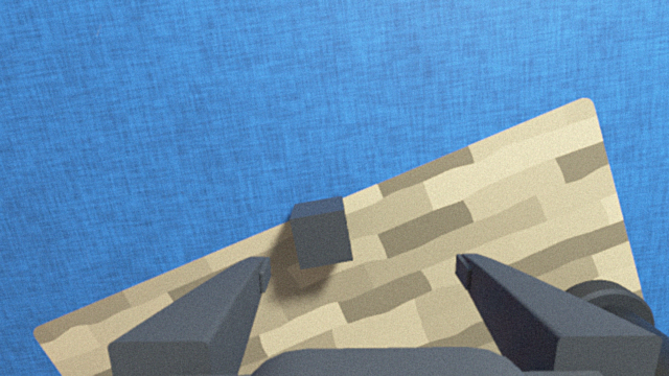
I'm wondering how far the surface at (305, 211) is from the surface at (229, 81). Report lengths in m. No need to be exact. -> 0.12 m or so.
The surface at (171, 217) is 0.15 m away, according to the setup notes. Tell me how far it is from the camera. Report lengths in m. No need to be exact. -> 0.15 m, going by the figure you gave.
